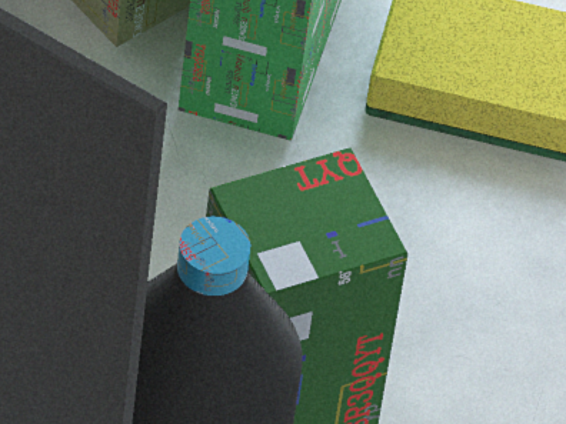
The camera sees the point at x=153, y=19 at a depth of 2.68 m.
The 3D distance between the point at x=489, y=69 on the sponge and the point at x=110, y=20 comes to 0.19 m.
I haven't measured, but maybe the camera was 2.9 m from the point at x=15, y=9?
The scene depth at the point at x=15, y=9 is 2.68 m.
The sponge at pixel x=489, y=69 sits 2.65 m from the camera.
